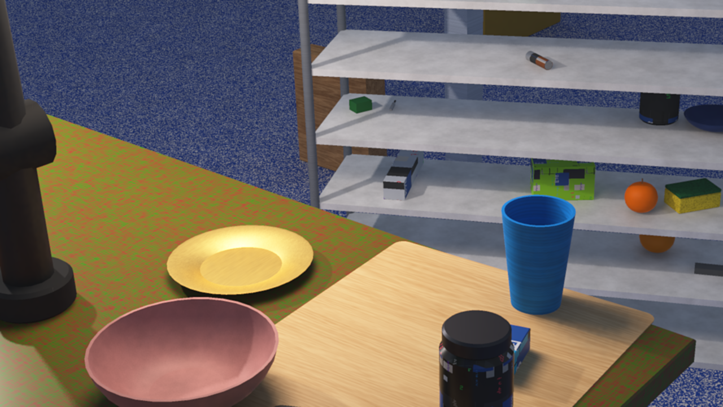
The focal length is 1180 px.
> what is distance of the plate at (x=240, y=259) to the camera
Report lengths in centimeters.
133.3
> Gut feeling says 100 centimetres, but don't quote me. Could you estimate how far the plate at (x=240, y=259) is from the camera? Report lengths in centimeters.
133.3
